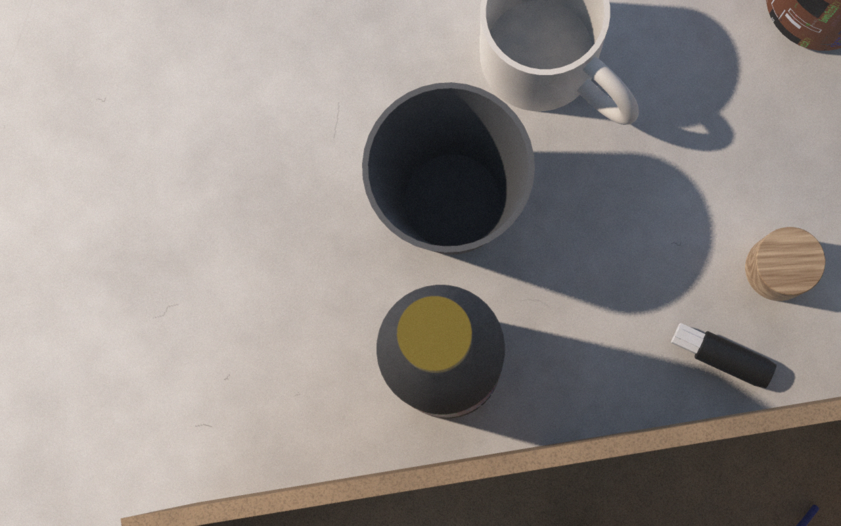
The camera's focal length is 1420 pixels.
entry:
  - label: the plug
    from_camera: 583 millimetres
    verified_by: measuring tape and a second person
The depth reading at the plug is 583 millimetres.
